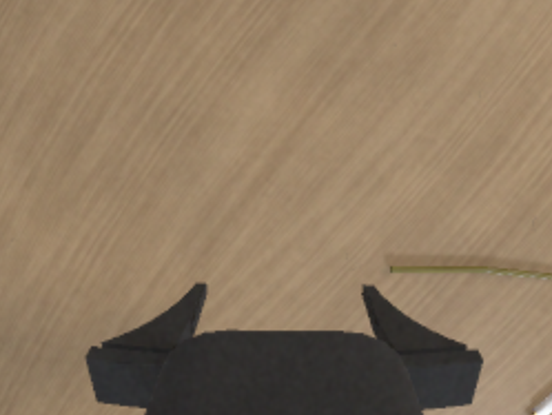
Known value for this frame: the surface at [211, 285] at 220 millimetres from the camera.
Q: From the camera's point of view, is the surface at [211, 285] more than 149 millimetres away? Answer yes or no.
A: Yes.
